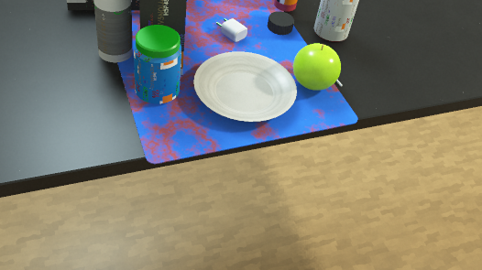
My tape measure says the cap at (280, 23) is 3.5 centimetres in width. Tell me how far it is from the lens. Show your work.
Physical span ≈ 3.5 cm (given)
Opposite edges: (268, 22), (293, 22)
Apparent span = 293 − 268 = 25 px
Focal length ≈ 520 px
Depth = focal length × physical span / apparent span = 520 × 3.5 / 25 = 72.8 cm
